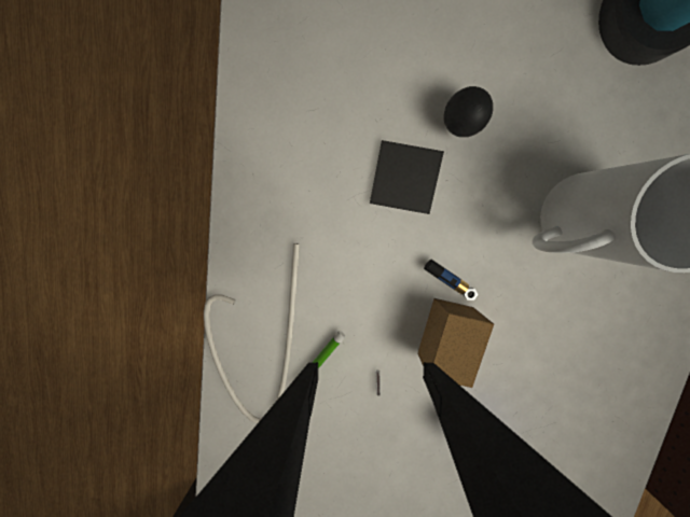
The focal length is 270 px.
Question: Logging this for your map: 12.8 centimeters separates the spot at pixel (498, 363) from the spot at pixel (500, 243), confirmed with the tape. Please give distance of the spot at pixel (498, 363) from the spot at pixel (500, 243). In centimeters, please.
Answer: 12.8 centimeters

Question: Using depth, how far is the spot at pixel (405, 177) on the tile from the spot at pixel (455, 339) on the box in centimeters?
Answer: 15.5 centimeters

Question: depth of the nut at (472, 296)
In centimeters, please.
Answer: 27.3 centimeters

